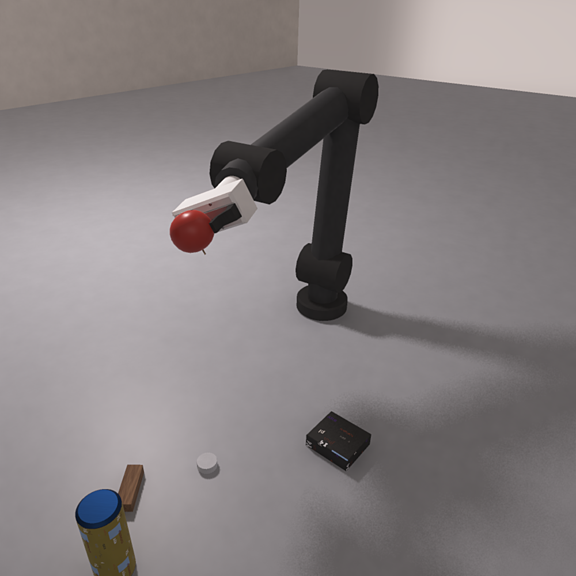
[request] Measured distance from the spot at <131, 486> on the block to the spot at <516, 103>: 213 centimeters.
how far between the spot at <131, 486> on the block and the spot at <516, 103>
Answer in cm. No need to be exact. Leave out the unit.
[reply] 213
